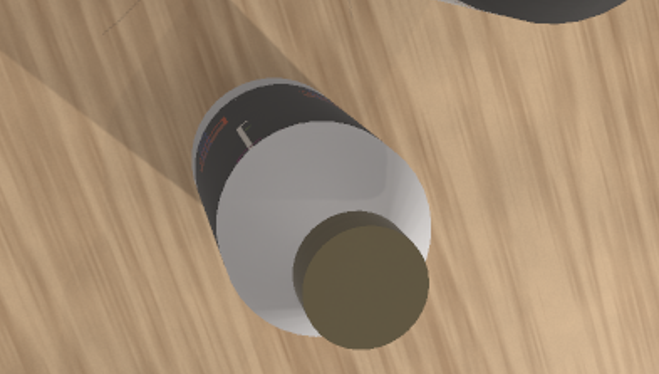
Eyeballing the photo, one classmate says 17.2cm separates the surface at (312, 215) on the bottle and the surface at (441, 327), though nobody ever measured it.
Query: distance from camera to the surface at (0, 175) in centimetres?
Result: The surface at (0, 175) has a depth from the camera of 36cm.
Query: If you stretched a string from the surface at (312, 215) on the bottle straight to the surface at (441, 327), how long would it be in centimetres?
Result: Going straight from the surface at (312, 215) on the bottle to the surface at (441, 327) covers 16.3cm.
